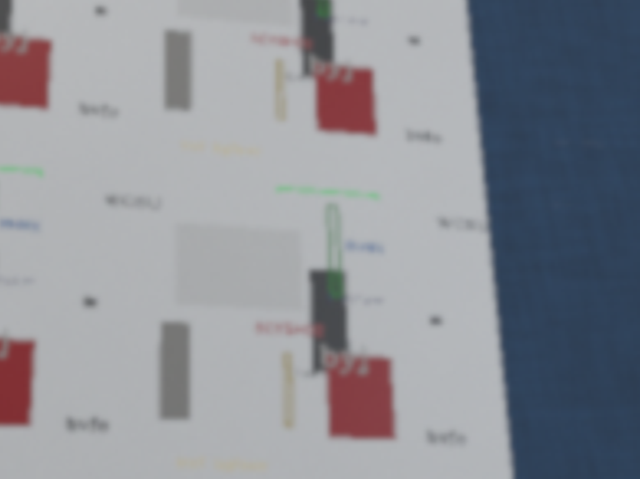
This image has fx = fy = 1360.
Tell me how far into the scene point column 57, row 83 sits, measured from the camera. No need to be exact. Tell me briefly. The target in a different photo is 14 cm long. Depth: 27 cm.
